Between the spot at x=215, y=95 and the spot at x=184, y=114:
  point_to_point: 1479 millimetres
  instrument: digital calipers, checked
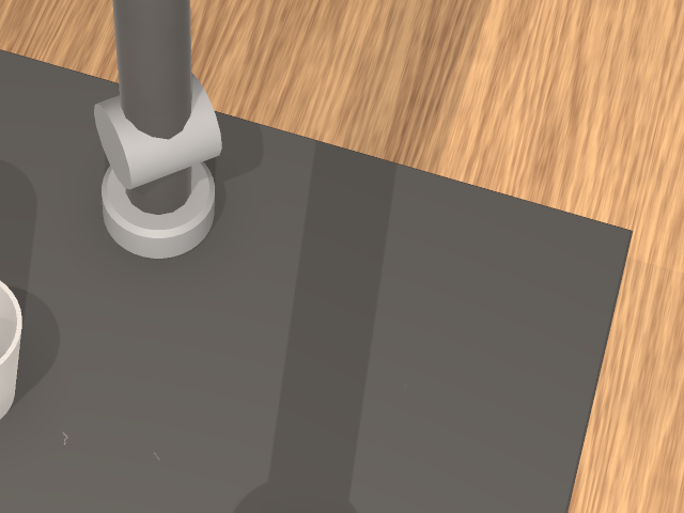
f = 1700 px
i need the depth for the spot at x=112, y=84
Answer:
~1535 millimetres
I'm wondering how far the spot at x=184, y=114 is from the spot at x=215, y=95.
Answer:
1479 millimetres
